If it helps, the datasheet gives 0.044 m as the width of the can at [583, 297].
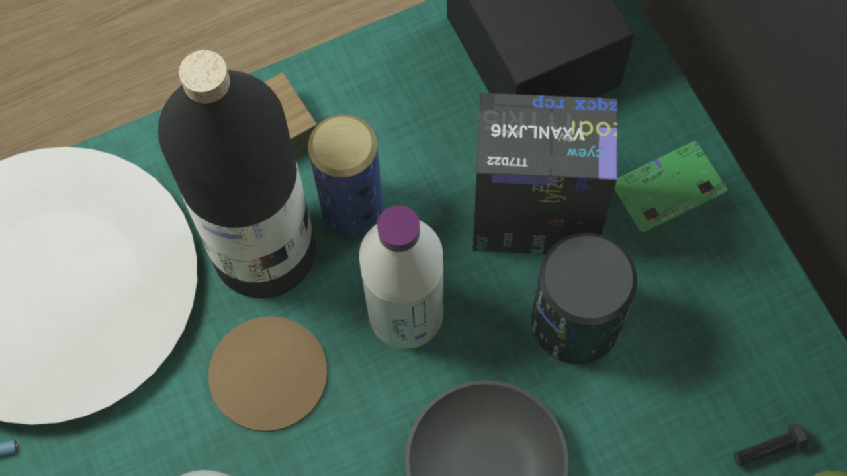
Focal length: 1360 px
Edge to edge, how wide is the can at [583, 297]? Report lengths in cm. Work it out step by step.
True size: about 4.4 cm (given)
So the width is 4.4 cm.
